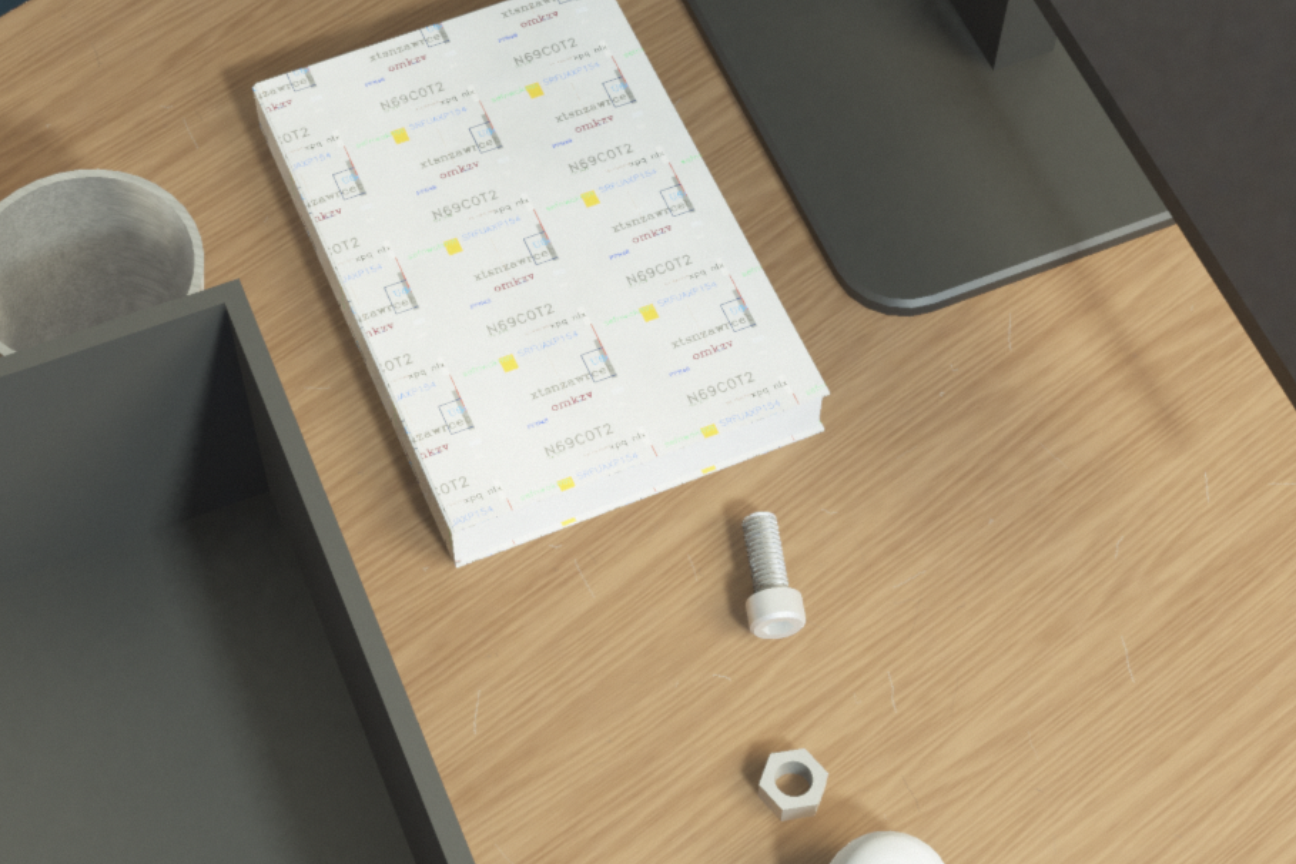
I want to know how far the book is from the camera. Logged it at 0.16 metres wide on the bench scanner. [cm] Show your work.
True size ~ 16.0 cm (your figure)
Endpoints: (356, 339), (713, 180)
Size in the image = sqrt((713 - 356)**2 + (339 - 180)**2) = 391 px
Focal length ~ 2540 px
Distance from the camera = focal length * true size / size in the image = 2540 * 16.0 / 391 = 103.9 cm
